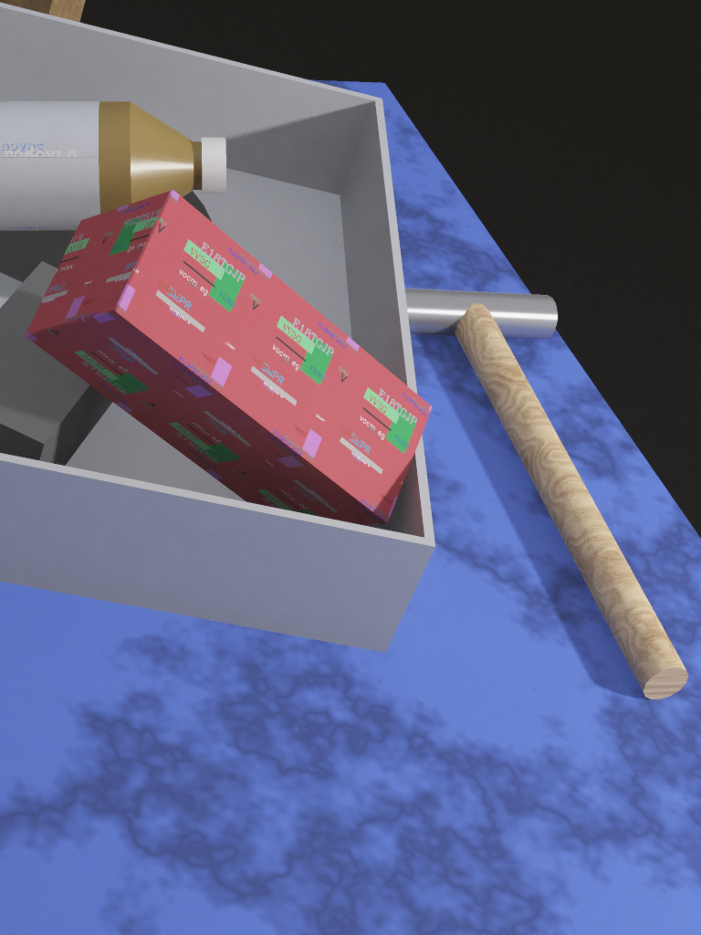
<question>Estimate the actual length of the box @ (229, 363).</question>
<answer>7.9 inches.</answer>
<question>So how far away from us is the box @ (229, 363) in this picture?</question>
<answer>38.2 inches.</answer>
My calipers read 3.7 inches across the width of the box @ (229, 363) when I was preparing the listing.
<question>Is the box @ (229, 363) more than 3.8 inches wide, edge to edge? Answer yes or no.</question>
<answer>No.</answer>
